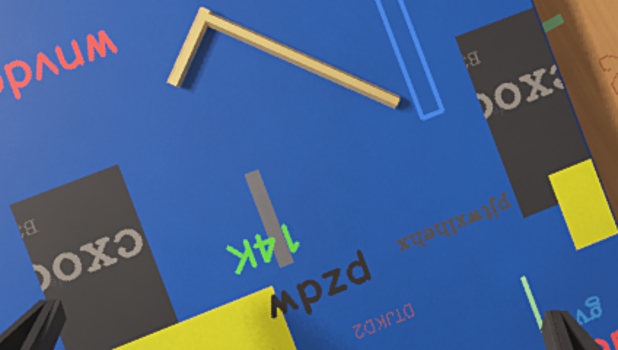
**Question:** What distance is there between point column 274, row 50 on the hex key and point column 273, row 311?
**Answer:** 2.5 inches

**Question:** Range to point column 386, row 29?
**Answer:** 6.9 inches

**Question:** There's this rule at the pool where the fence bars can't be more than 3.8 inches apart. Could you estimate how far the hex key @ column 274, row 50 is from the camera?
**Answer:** 6.7 inches

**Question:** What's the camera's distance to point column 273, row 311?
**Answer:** 6.9 inches

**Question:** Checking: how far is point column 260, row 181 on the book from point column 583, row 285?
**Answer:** 3.3 inches

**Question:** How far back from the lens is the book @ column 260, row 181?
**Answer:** 6.8 inches

